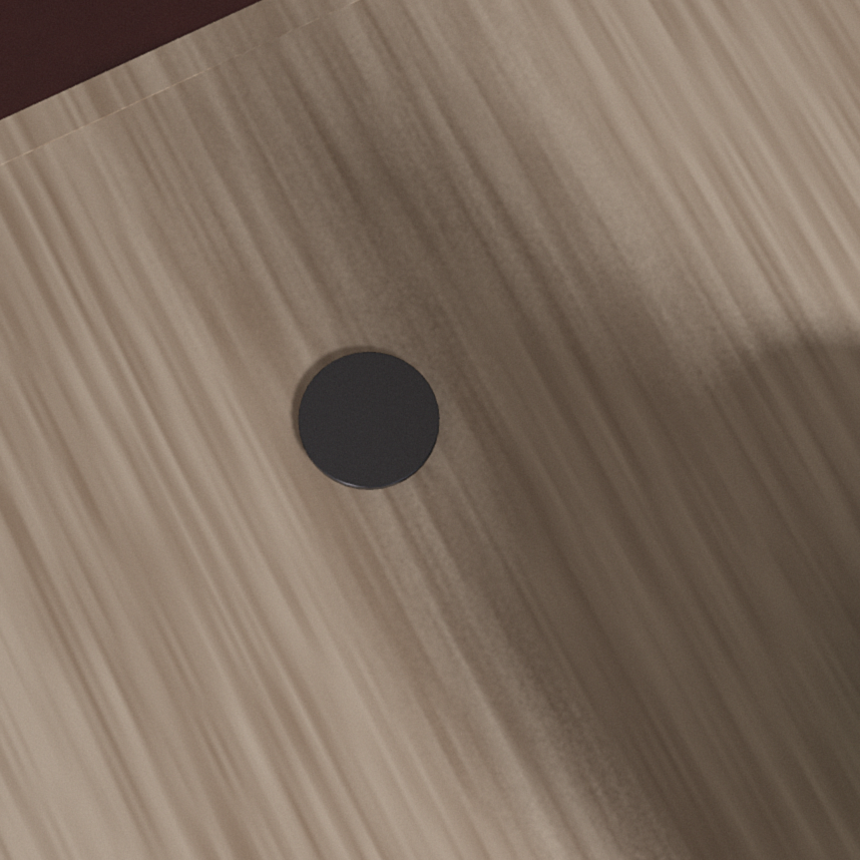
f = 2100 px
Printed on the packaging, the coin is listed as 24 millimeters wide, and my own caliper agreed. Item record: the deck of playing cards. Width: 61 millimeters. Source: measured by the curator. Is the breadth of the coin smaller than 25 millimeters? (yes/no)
Yes
